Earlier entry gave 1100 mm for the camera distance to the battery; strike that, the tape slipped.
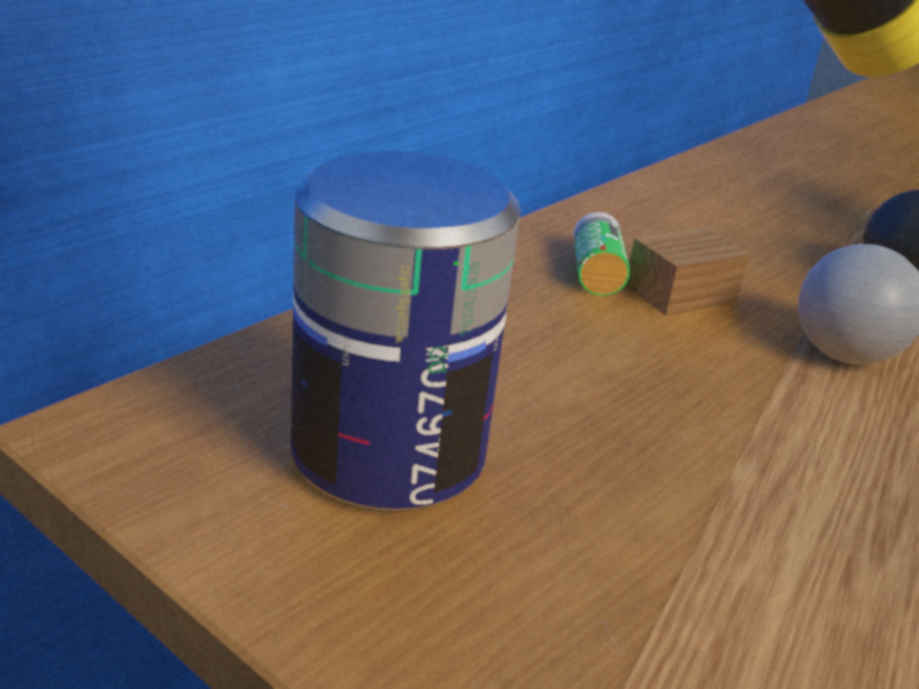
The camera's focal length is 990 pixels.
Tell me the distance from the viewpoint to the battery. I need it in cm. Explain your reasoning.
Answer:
Real size ≈ 2.5 cm
Edges: (577, 259), (624, 248)
Size in pixels = √((624 - 577)² + (259 - 248)²) = 48 px
Distance from the camera = focal length · real size / size in pixels = 990 · 2.5 / 48 = 51.6 cm
